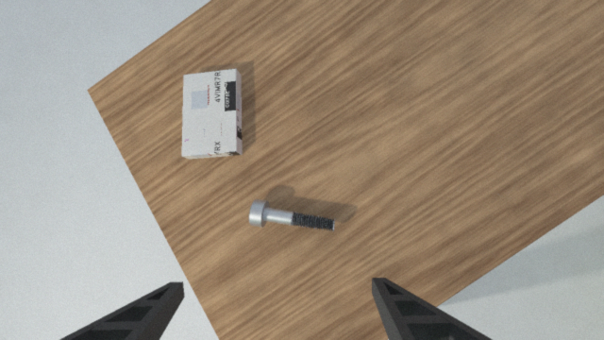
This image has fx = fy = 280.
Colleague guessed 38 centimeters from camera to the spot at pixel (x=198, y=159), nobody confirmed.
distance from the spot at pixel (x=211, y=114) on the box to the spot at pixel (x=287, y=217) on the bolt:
20 centimeters
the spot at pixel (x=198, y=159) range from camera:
45 centimeters
